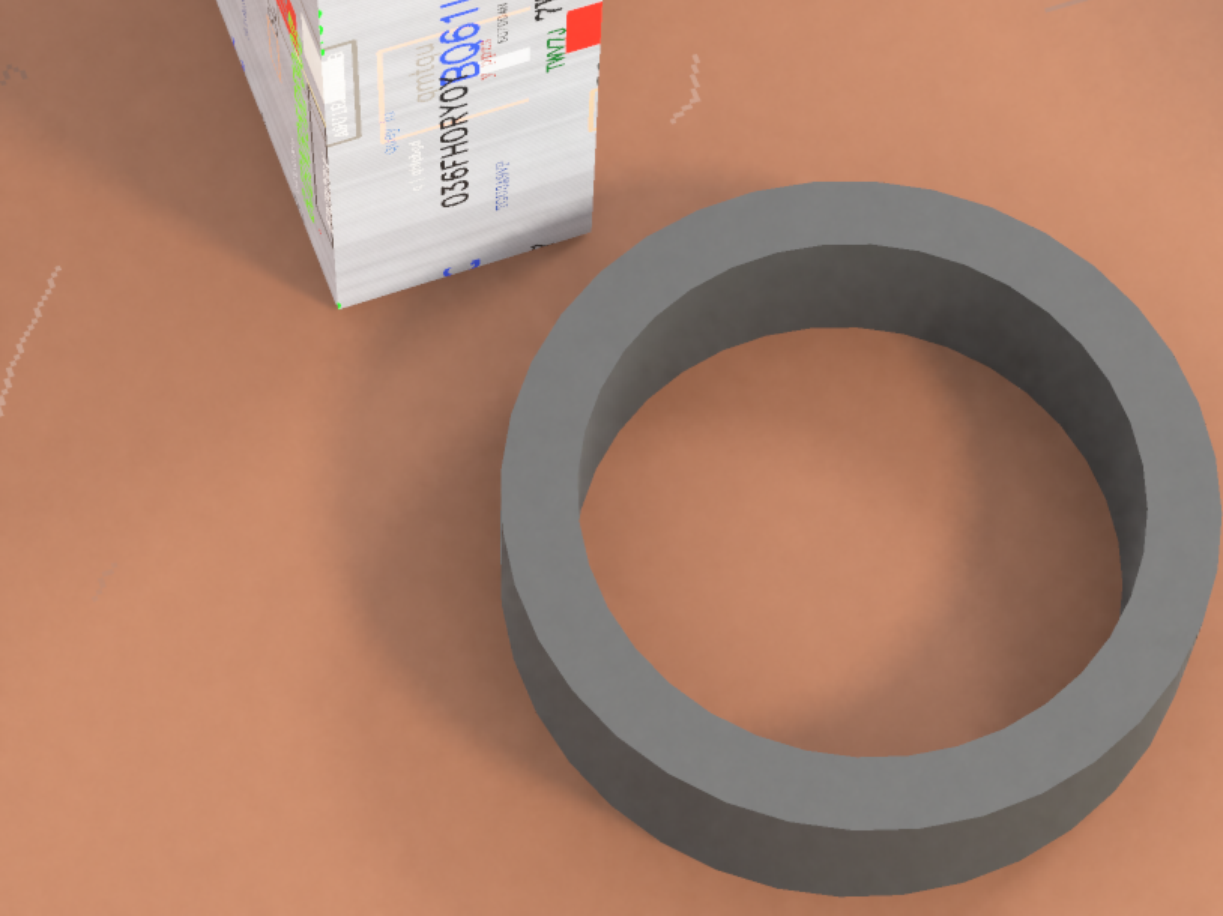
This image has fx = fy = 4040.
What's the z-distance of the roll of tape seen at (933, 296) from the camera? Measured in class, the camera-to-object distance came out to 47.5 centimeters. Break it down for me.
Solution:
Distance from the camera: about 47.5 cm, as given
No estimate is needed, so the answer is 47.5 cm.
